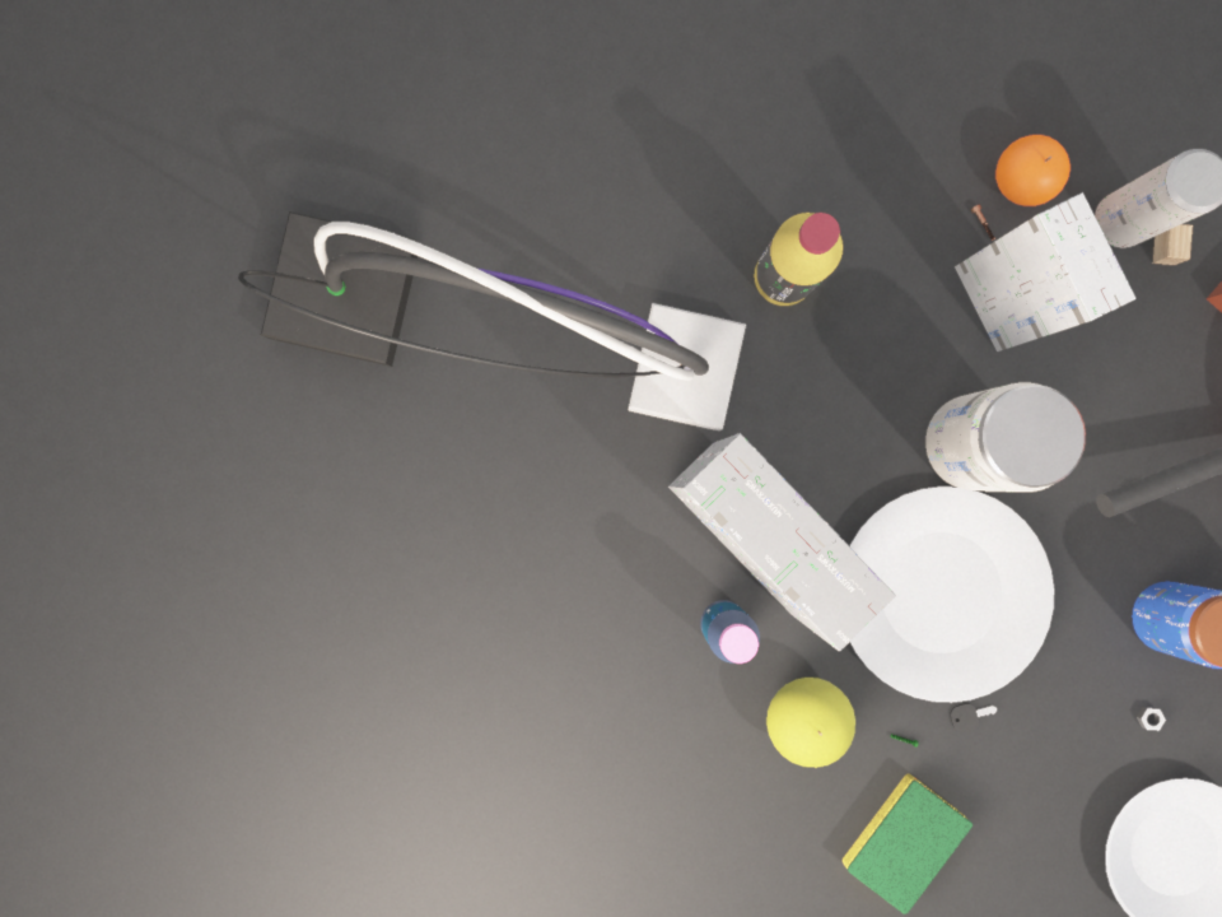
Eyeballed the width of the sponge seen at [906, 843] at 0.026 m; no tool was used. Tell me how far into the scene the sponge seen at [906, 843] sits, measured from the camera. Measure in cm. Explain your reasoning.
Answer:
Real span ≈ 7.4 cm
Opposite edges: (874, 819), (940, 869)
Span in pixels = √((940 - 874)² + (869 - 819)²) = 83 px
Focal length ≈ 1020 px
Depth = focal length × real span / span in pixels = 1020 × 7.4 / 83 = 90.9 cm
